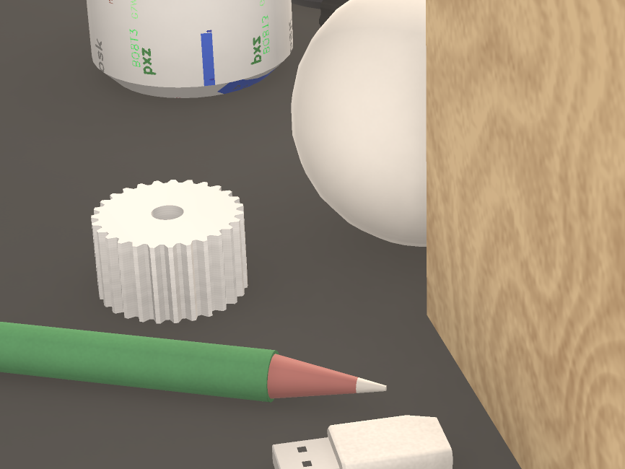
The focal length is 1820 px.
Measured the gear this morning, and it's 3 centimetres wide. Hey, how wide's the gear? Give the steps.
Physical size = 3.0 cm (your figure)
There's nothing to calculate: the width is 3.0 cm.
